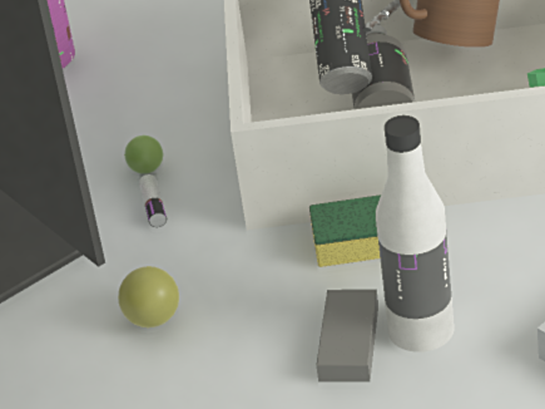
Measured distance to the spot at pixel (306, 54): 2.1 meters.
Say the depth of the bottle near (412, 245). The camera is 1.65 meters from the bottle near (412, 245).
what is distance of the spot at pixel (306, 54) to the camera The stated value is 2.1 meters.
